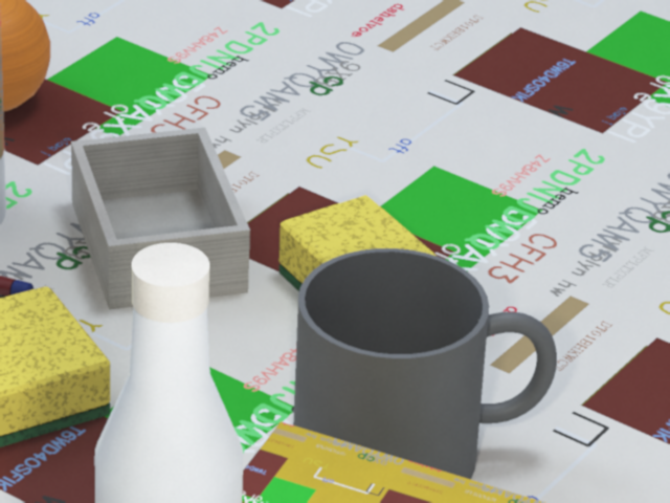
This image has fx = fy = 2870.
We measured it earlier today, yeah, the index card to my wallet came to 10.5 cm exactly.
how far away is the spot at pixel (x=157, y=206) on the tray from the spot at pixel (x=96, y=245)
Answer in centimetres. 7 cm
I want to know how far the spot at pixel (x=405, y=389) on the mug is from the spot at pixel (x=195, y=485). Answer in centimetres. 19.7 cm
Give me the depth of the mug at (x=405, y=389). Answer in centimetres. 131.3 cm
